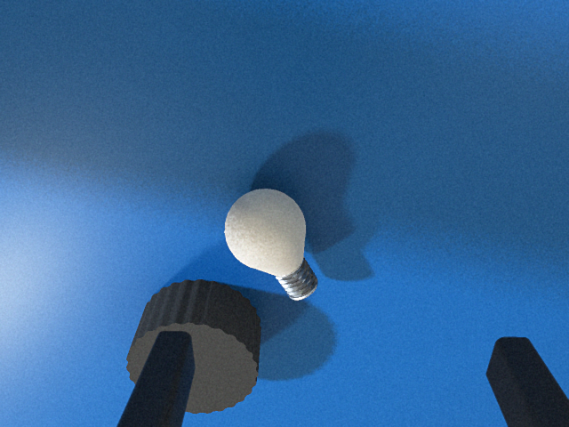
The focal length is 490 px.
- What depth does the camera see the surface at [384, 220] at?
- 0.198 m
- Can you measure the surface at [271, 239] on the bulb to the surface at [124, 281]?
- 0.084 m
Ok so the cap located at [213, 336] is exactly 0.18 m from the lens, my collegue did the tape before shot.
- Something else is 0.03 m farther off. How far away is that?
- 0.21 m
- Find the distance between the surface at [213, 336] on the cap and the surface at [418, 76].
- 0.114 m
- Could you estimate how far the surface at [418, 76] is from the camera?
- 0.155 m
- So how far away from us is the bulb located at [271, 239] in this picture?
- 0.155 m
